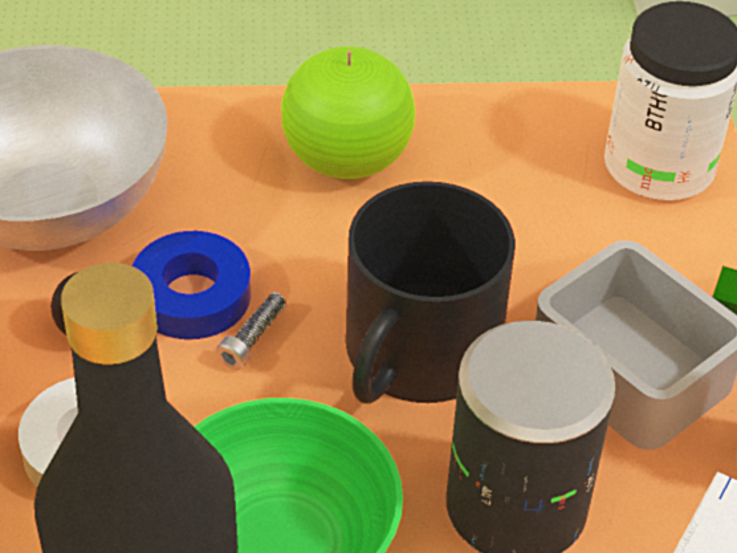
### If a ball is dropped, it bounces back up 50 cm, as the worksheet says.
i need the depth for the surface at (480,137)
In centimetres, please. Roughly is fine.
104 cm

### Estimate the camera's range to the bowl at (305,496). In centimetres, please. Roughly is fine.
84 cm

